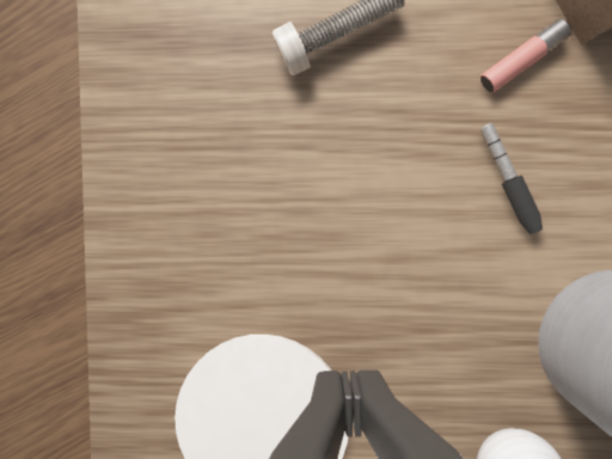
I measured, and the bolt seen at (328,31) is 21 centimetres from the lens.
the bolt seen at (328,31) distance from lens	21 centimetres
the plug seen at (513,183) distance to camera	21 centimetres
